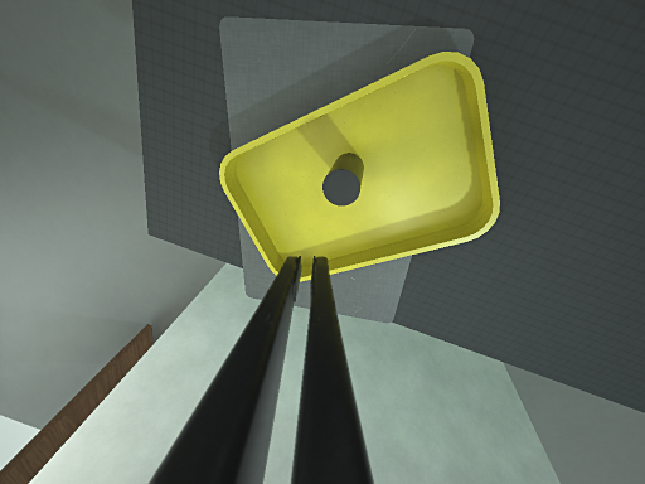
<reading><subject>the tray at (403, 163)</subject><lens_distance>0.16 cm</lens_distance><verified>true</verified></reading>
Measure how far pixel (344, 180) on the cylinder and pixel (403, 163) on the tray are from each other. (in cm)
approx. 10.2 cm

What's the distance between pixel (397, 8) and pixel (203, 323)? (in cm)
approx. 72.7 cm

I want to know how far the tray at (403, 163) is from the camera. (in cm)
I think there's been a mix-up: it looks like 30.6 cm, not 0.16 cm.

